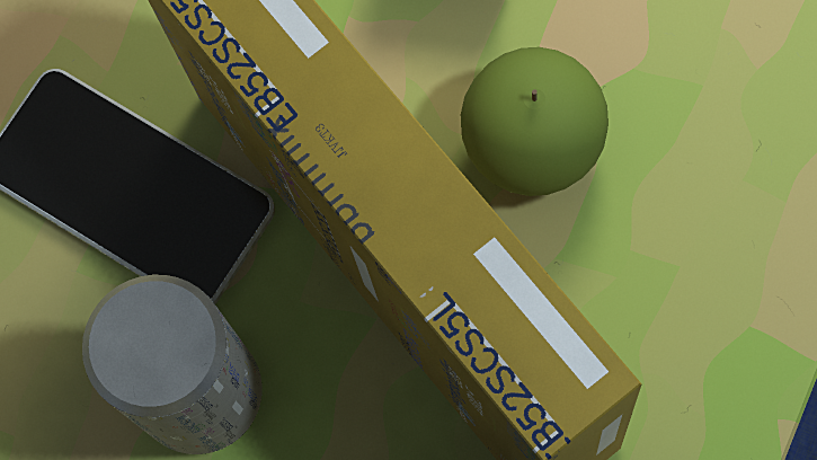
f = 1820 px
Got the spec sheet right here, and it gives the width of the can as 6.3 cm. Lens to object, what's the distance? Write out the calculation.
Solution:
Real size = 6.3 cm (as stated)
Opposite edges: (116, 408), (229, 323)
Size in the image = sqrt((229 - 116)^2 + (408 - 323)^2) = 141 px
Distance = focal length * real size / size in the image = 1820 * 6.3 / 141 = 81.3 cm
